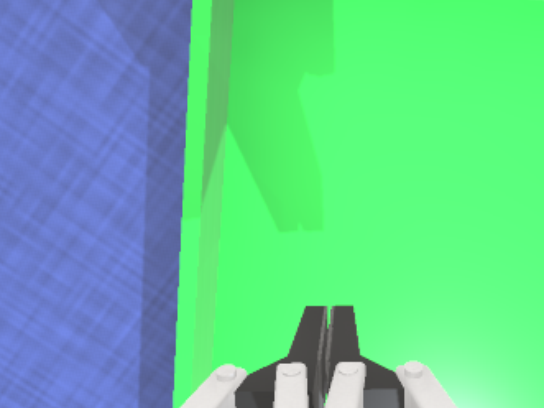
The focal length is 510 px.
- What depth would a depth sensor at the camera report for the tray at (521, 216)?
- Around 16.5 cm.
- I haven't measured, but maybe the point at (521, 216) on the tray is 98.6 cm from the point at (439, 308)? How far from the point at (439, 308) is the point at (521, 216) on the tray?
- Around 4.3 cm.
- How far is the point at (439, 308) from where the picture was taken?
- Around 17.8 cm.
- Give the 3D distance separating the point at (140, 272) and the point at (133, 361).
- Around 3.4 cm.
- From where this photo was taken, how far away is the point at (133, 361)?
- Around 20.4 cm.
